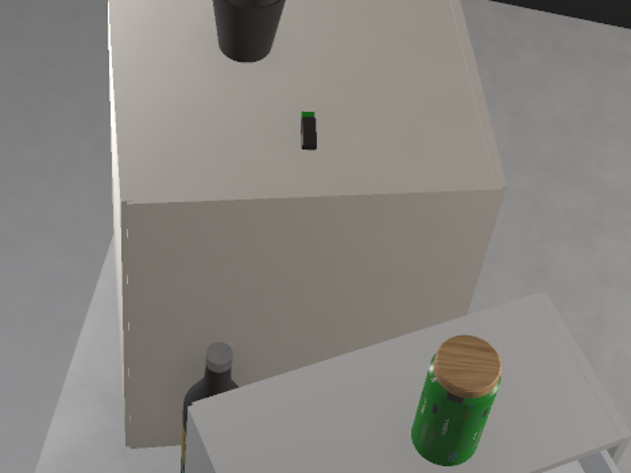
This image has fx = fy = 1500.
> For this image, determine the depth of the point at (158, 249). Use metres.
Estimated at 1.61 meters.
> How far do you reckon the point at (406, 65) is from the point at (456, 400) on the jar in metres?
That's roughly 0.43 meters.
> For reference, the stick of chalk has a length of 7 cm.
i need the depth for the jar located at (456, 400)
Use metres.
Roughly 1.44 meters.
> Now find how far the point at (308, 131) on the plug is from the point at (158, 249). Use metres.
0.2 meters or so.
